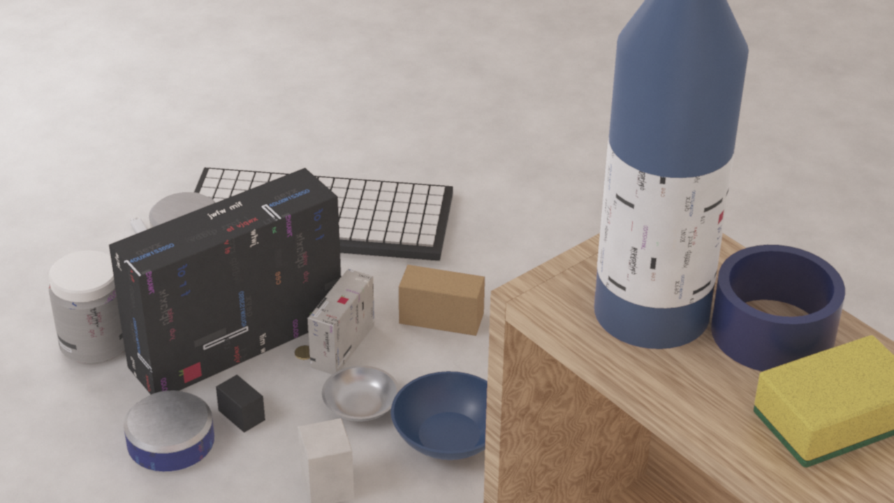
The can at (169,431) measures 0.08 m across.
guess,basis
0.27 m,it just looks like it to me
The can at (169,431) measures 0.08 m across.
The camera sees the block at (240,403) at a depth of 1.55 m.
